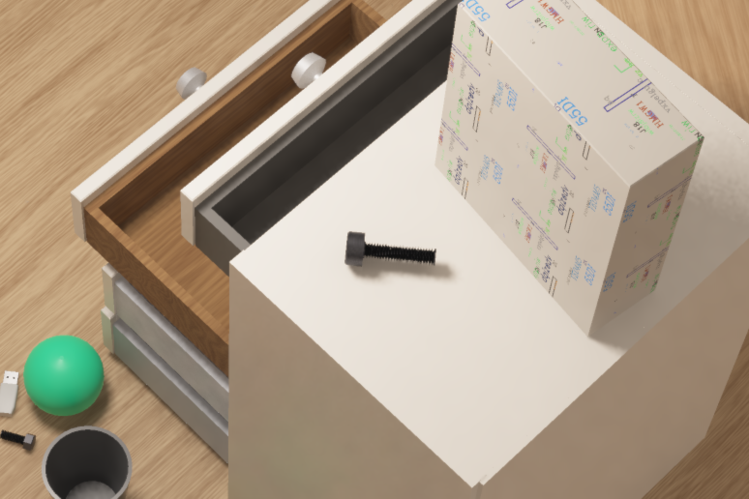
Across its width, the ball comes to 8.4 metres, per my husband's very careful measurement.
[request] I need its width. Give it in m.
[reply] It looks closer to 0.07 metres, so I'd double-check that 8.4 metres.
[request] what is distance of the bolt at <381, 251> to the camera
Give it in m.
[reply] 1.67 metres
